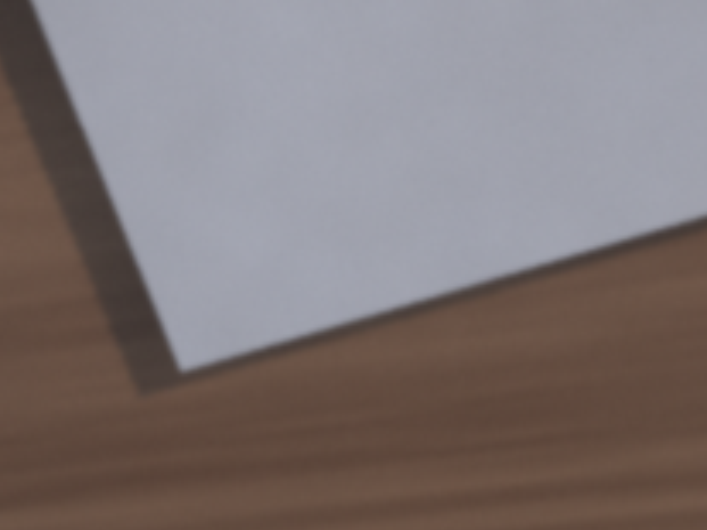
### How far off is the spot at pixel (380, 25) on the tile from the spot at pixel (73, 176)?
roughly 0.048 m

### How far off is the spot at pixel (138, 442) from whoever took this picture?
I'd say 0.286 m.

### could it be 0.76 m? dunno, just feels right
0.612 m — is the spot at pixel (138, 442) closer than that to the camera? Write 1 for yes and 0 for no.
1

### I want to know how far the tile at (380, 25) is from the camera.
Close to 0.249 m.

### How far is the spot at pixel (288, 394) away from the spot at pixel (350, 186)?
Roughly 0.04 m.

